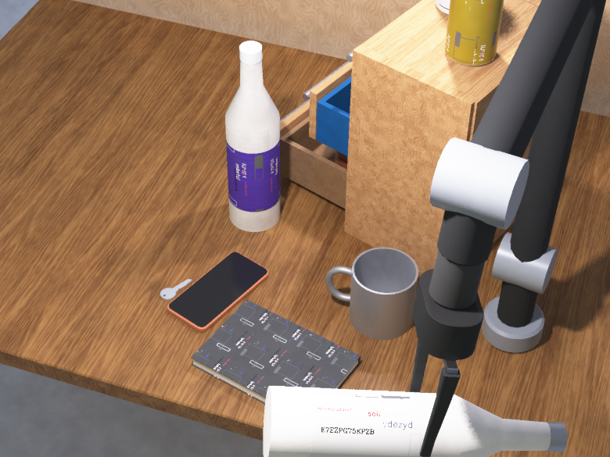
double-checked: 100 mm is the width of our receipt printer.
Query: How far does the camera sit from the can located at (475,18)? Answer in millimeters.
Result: around 1422 mm
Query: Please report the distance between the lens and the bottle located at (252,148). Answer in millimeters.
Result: around 1605 mm
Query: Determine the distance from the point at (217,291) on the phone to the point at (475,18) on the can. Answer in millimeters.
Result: around 516 mm
